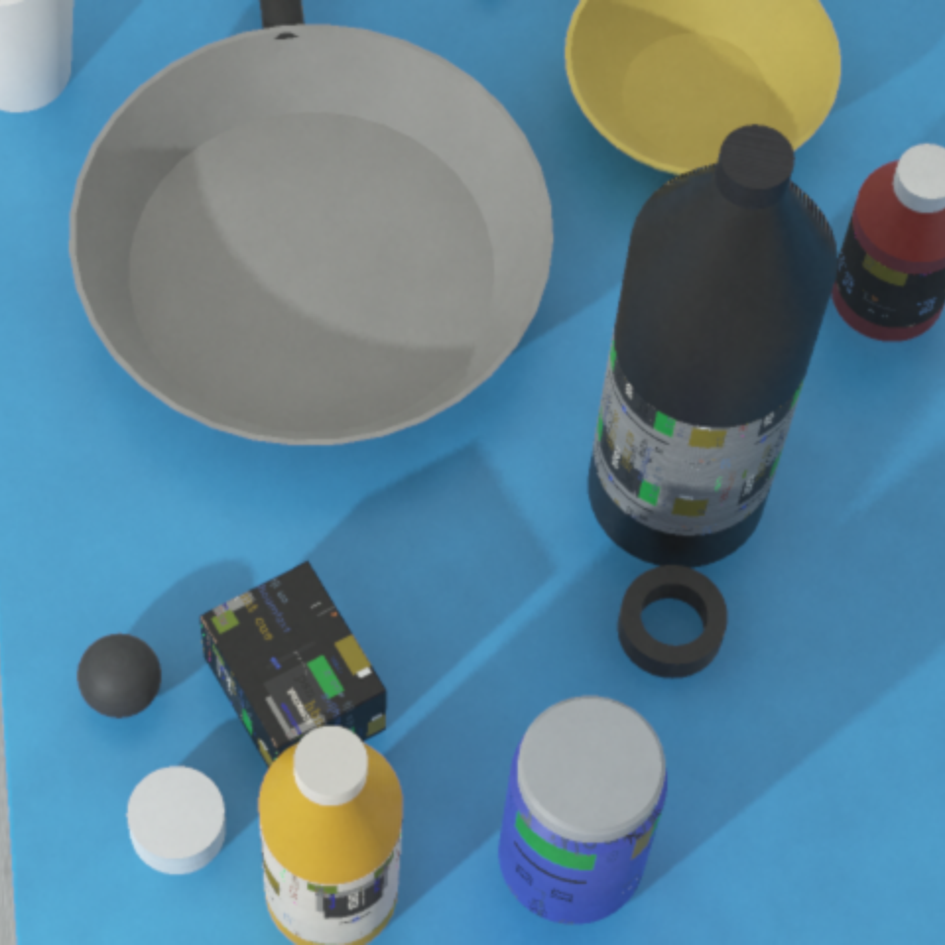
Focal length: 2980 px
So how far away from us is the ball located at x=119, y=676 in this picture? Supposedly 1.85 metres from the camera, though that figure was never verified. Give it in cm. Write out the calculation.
Physical size ≈ 3.8 cm
Opposite edges: (77, 676), (160, 676)
Apparent size = 160 - 77 = 83 px
Depth = focal length * physical size / apparent size = 2980 * 3.8 / 83 = 136.4 cm
